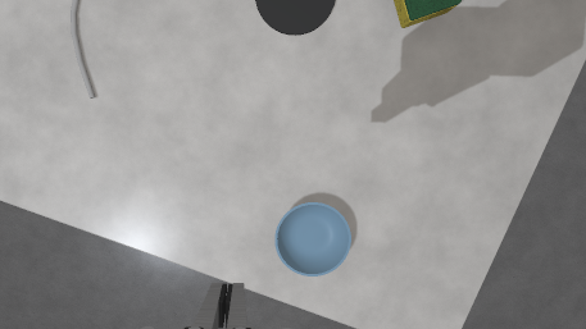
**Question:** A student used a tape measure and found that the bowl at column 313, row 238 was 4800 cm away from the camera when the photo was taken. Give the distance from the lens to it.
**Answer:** Roughly 42.9 cm. The 4800 cm figure must have the wrong number or unit.

